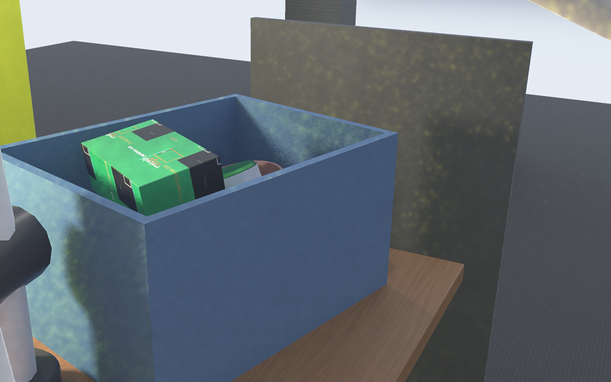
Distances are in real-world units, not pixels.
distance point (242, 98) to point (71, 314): 17 in
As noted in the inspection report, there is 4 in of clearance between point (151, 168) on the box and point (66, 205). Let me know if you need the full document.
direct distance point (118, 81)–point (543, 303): 153 in
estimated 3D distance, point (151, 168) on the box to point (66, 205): 4 in
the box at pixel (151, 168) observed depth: 30 in
